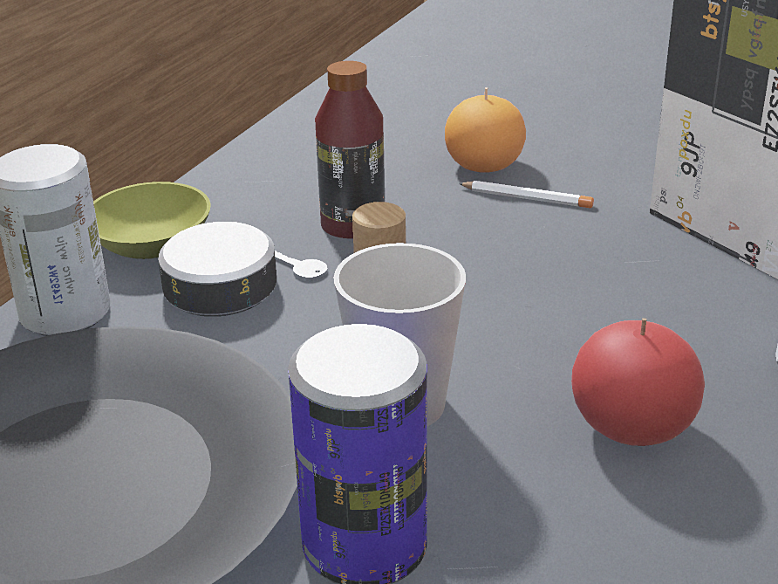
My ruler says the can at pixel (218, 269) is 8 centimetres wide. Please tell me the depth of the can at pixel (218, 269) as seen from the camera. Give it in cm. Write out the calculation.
Physical size ~ 8.0 cm (as stated)
Opposite edges: (161, 275), (275, 262)
Size in pixels = sqrt((275 - 161)**2 + (275 - 262)**2) = 115 px
Focal length ~ 1080 px
Depth = focal length * physical size / size in pixels = 1080 * 8.0 / 115 = 75.1 cm
